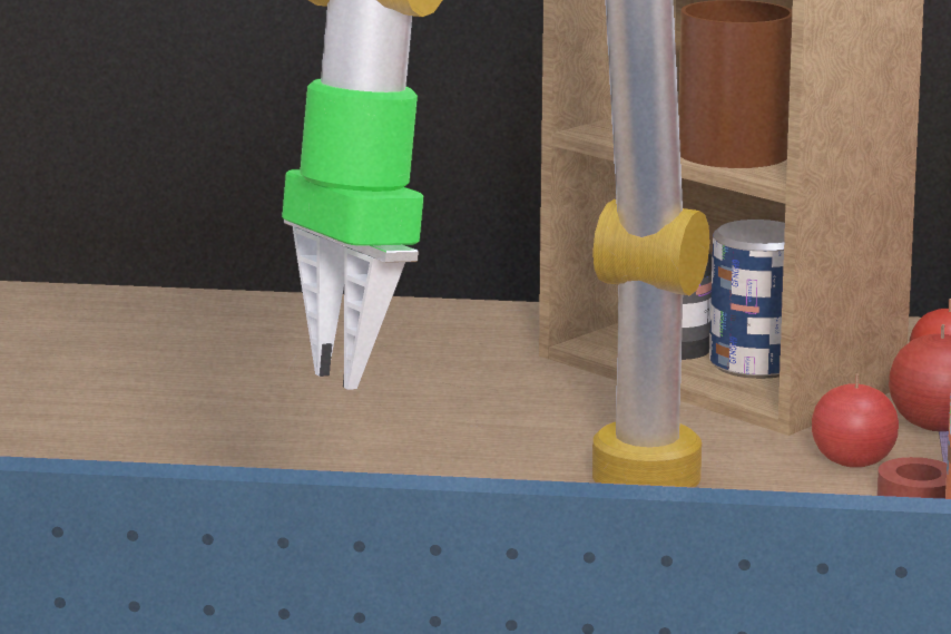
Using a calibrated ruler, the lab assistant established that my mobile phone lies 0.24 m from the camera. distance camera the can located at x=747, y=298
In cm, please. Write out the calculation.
Real size: about 5.5 cm
Endpoints: (712, 297), (781, 299)
Size in the image = sqrt((781 - 712)^2 + (299 - 297)^2) = 69 px
Focal length: about 2640 px
Distance from the camera = focal length * real size / size in the image = 2640 * 5.5 / 69 = 210.4 cm
